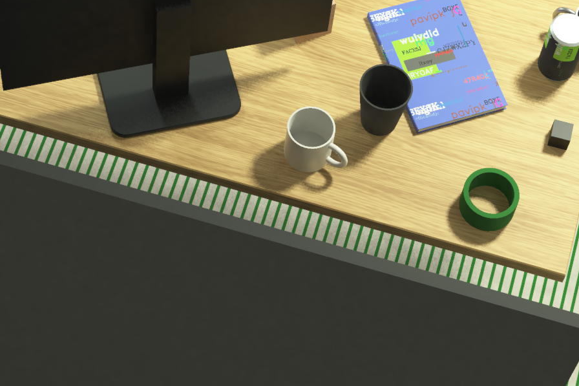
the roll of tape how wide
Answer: Around 0.3 feet.
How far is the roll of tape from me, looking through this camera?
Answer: Around 10 feet.
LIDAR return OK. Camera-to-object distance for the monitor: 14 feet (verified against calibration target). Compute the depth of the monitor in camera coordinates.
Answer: 14 feet.
